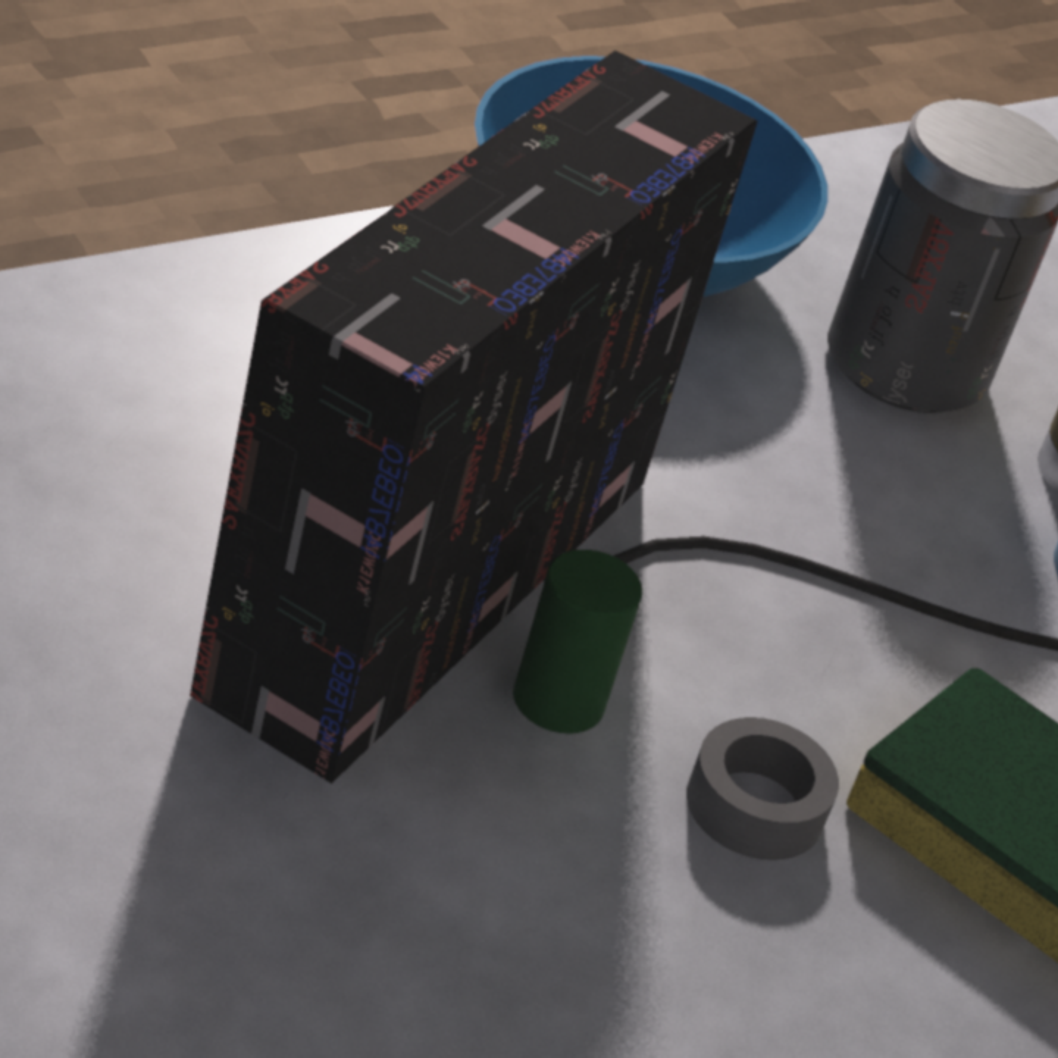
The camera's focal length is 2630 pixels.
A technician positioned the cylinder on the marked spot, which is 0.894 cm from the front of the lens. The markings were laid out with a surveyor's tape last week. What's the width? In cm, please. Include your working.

0.894 cm can't be right, so I'll go by the picture.
Distance ≈ 89.4 cm
Edges: (531, 626), (622, 656)
Apparent size = √((622 − 531)² + (656 − 626)²) = 96 px
Physical size = distance × apparent size ÷ focal length = 89.4 × 96 ÷ 2630 = 3.3 cm
